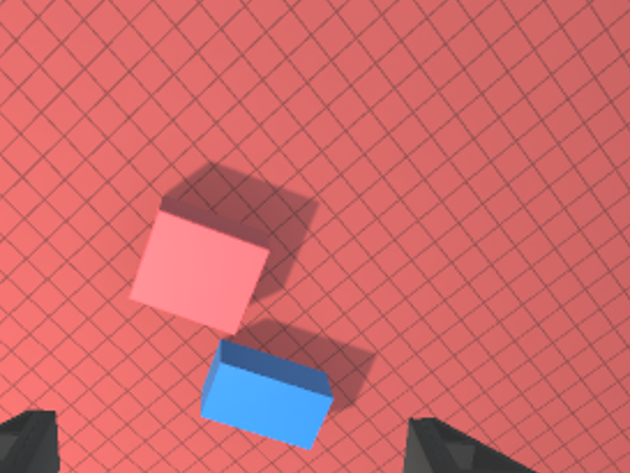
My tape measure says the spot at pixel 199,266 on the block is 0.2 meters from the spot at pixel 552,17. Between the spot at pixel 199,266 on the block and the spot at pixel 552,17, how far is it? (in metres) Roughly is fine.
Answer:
0.2 meters.
